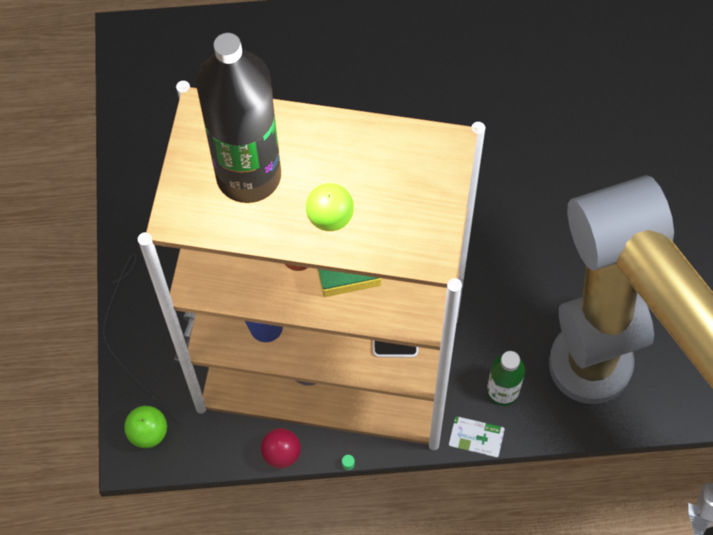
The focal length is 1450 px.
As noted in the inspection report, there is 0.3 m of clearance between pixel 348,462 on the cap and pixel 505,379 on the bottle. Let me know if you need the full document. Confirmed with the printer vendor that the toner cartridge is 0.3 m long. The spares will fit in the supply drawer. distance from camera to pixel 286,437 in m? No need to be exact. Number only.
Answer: 2.4
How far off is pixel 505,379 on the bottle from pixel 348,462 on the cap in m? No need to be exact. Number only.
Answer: 0.3
